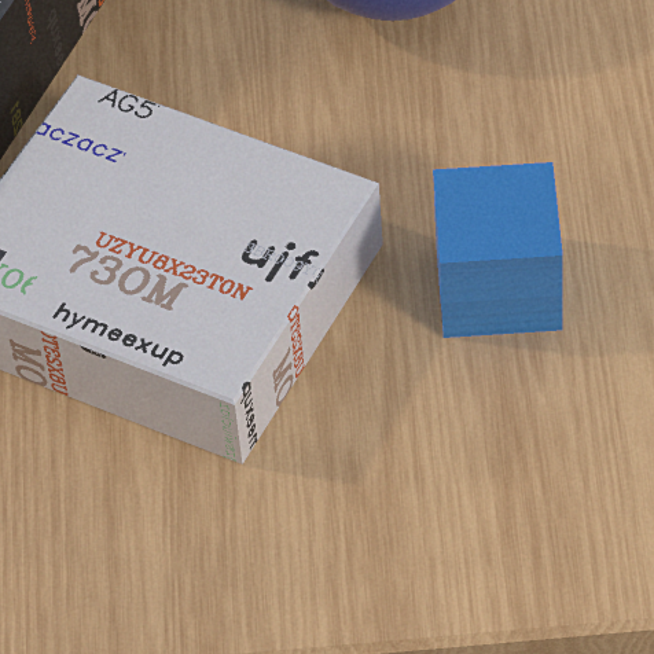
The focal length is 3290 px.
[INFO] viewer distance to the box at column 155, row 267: 0.771 m
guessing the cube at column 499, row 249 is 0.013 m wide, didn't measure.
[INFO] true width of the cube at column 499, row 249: 0.029 m
